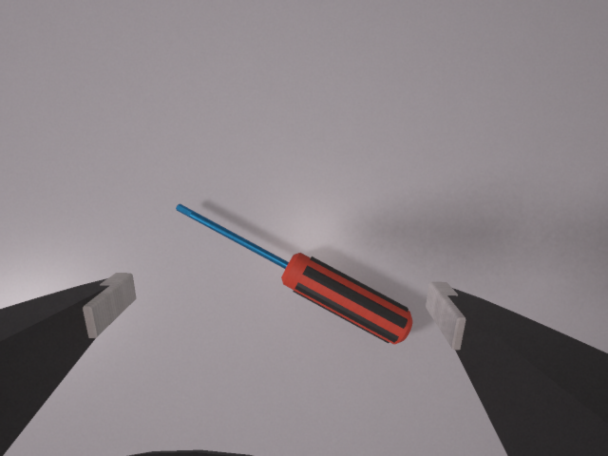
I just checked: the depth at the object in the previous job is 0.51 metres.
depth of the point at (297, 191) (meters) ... 0.21
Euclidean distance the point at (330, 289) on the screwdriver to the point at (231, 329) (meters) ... 0.07
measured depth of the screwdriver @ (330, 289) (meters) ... 0.18
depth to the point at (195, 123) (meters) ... 0.21
